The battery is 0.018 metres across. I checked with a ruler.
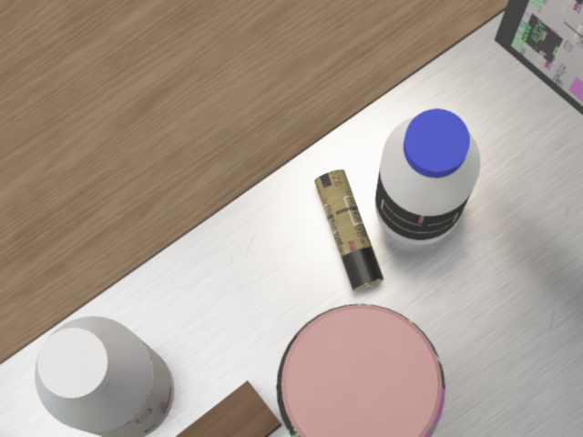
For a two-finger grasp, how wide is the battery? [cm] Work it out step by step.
Physical span = 1.8 cm (your figure)
There's nothing to calculate: the width is 1.8 cm.
